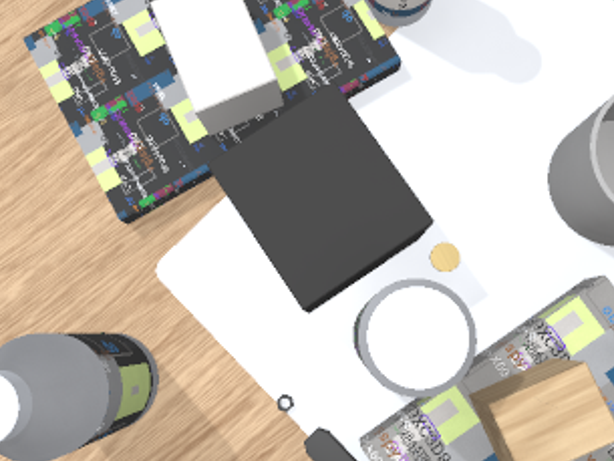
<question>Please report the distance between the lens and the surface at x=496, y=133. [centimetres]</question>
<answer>45.9 cm</answer>
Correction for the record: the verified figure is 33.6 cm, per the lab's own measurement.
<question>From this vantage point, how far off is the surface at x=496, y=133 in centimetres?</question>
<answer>33.6 cm</answer>
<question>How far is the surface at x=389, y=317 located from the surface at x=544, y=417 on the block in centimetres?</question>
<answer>7.4 cm</answer>
